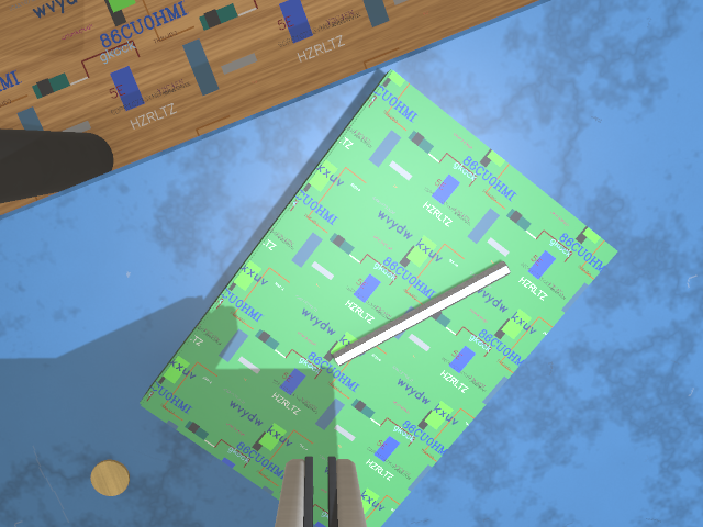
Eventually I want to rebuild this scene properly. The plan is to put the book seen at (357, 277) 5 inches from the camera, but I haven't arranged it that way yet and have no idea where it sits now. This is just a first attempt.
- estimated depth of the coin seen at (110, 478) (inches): 11
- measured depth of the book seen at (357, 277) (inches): 10
